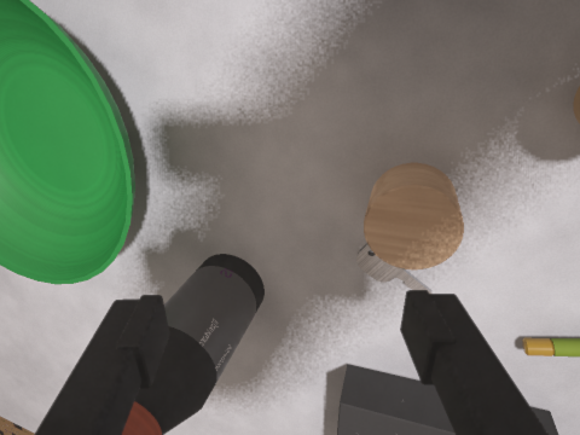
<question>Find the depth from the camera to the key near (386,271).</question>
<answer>20.9 cm</answer>
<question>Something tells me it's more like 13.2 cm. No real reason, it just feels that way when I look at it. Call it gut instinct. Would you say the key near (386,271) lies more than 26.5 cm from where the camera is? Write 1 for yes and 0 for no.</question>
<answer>0</answer>
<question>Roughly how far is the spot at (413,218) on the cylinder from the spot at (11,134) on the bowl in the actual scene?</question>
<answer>25.9 cm</answer>
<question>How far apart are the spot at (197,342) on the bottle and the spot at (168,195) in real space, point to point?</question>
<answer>9.8 cm</answer>
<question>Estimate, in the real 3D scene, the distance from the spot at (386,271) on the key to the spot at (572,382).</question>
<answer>11.6 cm</answer>
